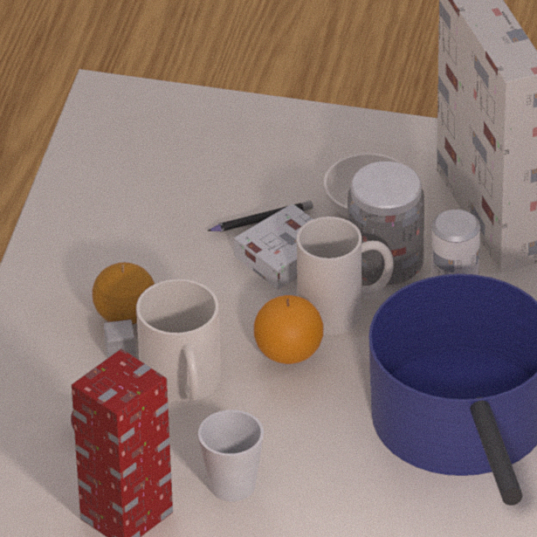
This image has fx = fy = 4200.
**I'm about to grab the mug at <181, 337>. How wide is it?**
0.09 m

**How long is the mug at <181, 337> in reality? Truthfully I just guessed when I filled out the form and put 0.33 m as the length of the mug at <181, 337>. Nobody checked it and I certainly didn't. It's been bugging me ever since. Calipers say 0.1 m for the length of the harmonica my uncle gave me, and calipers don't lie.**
0.13 m

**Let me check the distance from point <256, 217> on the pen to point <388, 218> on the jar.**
0.21 m

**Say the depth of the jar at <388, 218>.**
4.67 m

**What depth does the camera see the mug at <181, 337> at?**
4.52 m

